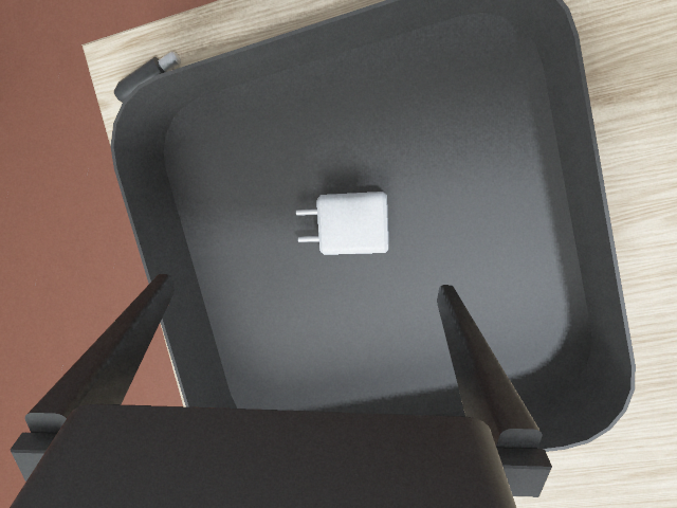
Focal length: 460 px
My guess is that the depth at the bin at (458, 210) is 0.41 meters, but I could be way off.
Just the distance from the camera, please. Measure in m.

0.309

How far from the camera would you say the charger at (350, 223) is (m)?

0.305

